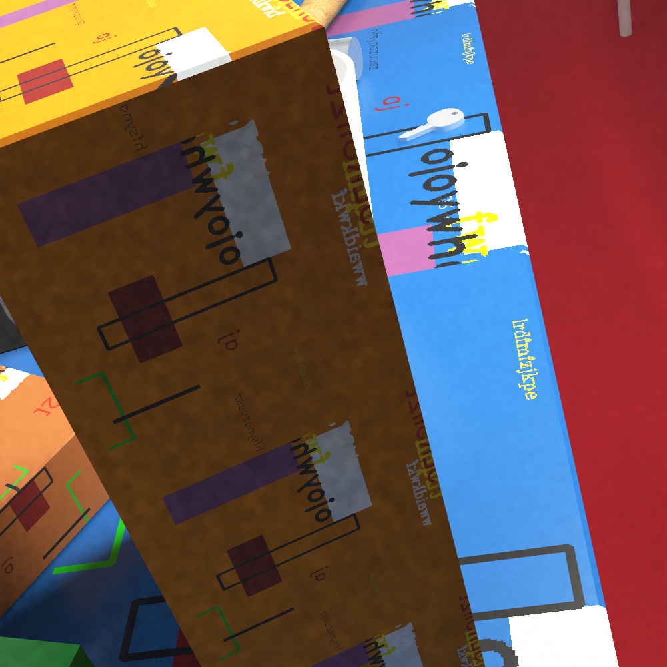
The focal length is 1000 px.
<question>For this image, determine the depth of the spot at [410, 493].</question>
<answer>About 18.9 centimeters.</answer>
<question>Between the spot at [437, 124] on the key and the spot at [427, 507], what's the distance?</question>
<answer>About 40 centimeters.</answer>
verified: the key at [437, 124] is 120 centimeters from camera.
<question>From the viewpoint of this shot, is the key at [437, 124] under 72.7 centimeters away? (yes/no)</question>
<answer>No.</answer>
